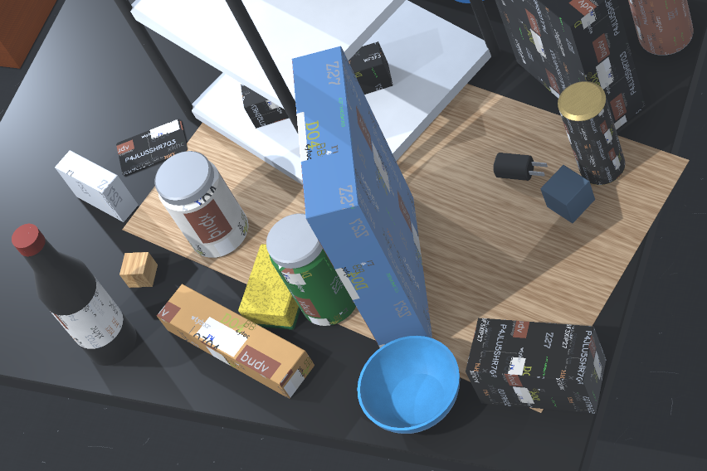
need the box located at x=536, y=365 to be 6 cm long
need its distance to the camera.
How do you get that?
True size ~ 14.1 cm
Edge pixels: (468, 358), (603, 370)
Size in pixels = sqrt((603 - 468)**2 + (370 - 358)**2) = 136 px
Focal length ~ 1760 px
Depth = focal length * true size / size in pixels = 1760 * 14.1 / 136 = 182.5 cm
